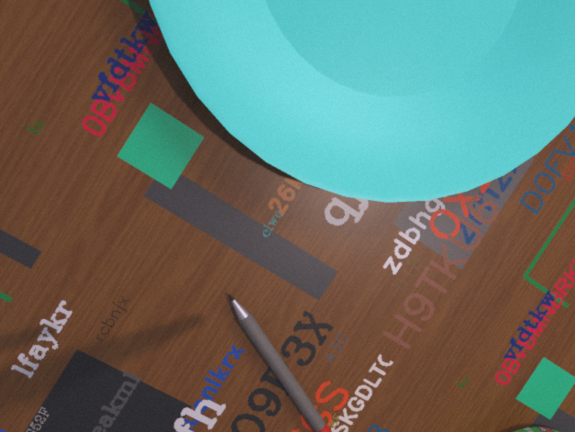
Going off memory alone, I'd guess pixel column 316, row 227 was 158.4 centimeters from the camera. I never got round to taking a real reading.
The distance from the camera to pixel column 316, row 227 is 27.8 centimeters.
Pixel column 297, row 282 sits 28.1 centimeters from the camera.
